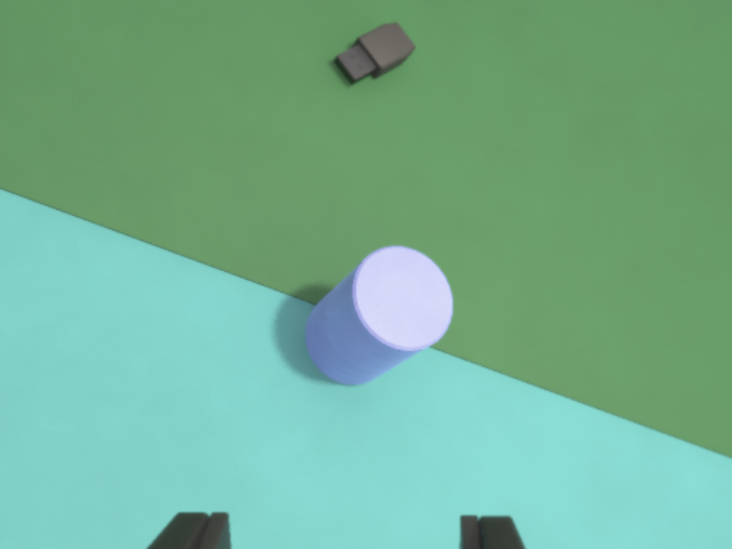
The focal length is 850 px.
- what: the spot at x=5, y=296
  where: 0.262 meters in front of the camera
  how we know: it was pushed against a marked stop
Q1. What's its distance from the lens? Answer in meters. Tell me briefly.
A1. That's 0.262m.

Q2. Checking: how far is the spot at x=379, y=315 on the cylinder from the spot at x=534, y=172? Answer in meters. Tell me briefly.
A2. 0.135m

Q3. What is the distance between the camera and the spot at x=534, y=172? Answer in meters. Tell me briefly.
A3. The camera is 0.354m from the spot at x=534, y=172.

